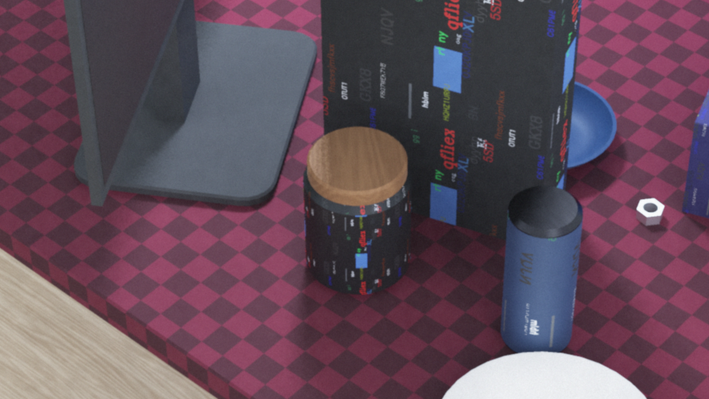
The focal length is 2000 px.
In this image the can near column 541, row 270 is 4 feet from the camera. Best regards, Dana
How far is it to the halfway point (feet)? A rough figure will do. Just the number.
2
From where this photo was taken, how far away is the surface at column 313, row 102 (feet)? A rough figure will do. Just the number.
5
